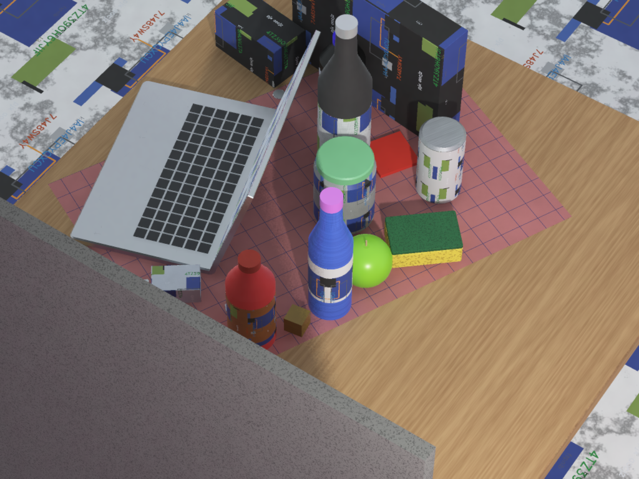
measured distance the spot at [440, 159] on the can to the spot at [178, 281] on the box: 40 centimeters
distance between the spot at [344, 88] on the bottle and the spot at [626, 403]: 110 centimeters
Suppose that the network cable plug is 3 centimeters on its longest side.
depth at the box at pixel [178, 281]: 255 centimeters
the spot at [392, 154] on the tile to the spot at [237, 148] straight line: 23 centimeters
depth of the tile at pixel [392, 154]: 272 centimeters
